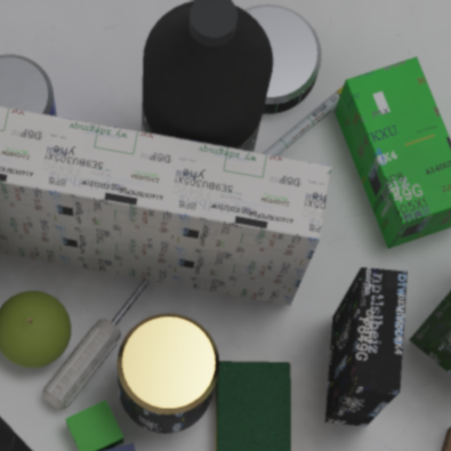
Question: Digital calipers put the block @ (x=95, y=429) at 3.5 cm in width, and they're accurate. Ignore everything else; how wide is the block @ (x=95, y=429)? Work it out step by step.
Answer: True span ≈ 3.5 cm (as stated)
No estimate is needed, so the answer is 3.5 cm.
